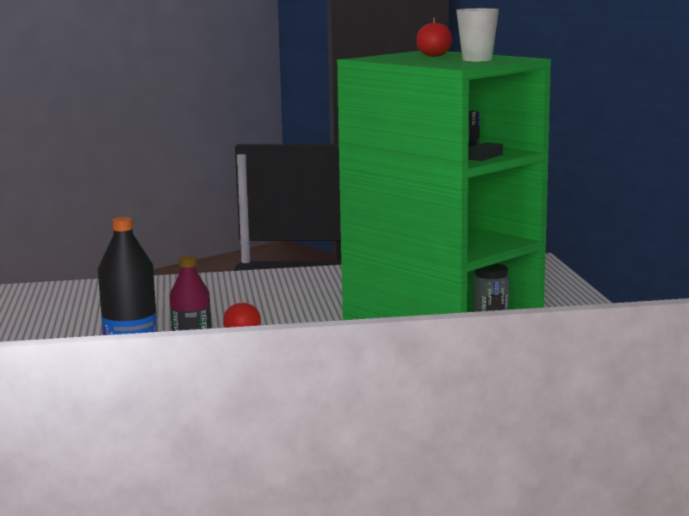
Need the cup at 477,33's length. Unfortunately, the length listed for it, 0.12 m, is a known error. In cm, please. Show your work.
Depth ≈ 209.0 cm
Opposite edges: (477, 9), (477, 60)
Size in the image = 60 − 9 = 51 px
Focal length ≈ 1180 px
Real size = depth × size in the image / focal length = 209.0 × 51 / 1180 = 9.0 cm
